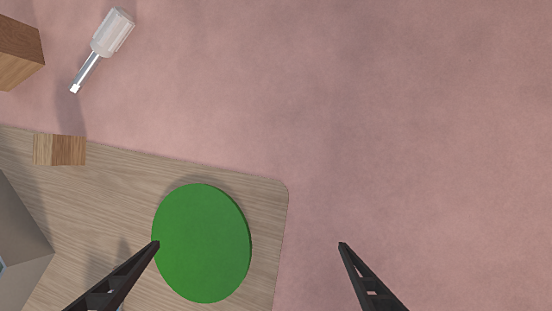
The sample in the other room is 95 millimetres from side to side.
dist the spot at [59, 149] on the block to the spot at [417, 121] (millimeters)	303
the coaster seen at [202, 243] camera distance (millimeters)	200
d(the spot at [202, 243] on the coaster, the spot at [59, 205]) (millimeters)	188
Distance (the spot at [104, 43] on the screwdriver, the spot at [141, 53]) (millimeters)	32
